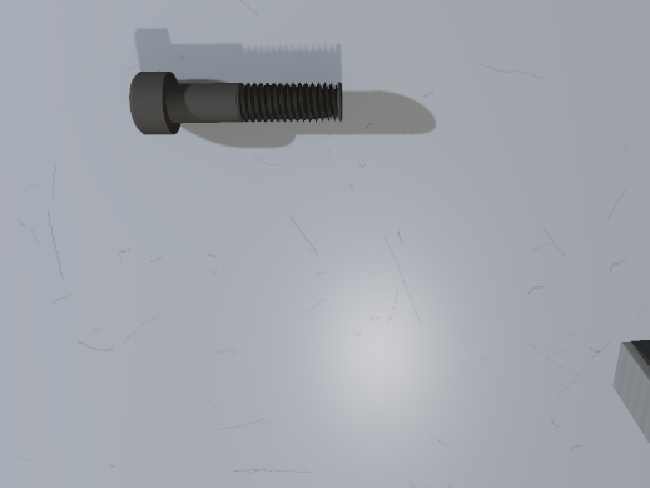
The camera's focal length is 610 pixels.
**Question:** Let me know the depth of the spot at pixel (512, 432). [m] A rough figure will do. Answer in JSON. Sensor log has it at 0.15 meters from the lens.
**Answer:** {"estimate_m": 0.15}

